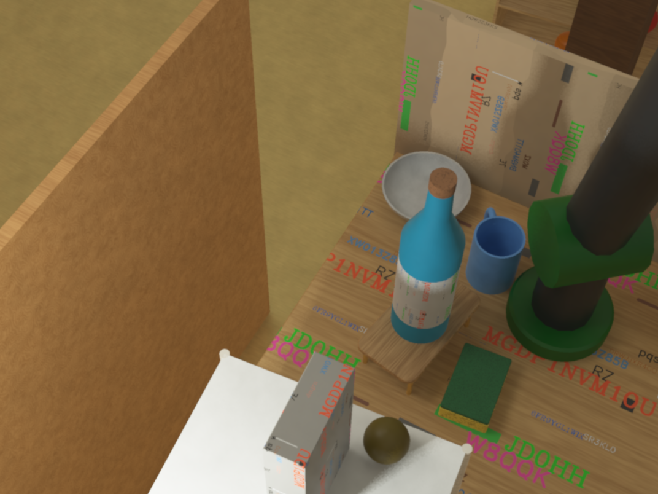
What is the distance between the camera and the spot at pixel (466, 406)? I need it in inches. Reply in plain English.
Estimated at 52 inches.
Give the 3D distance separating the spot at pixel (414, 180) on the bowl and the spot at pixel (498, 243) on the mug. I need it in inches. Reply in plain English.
Estimated: 7 inches.
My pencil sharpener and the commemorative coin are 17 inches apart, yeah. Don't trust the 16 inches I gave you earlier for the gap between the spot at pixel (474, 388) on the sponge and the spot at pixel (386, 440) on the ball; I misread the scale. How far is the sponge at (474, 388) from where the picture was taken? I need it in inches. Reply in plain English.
Looks like 53 inches.
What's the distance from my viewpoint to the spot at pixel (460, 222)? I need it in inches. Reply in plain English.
60 inches.
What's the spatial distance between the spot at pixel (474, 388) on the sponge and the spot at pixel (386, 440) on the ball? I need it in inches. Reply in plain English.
I get 15 inches.
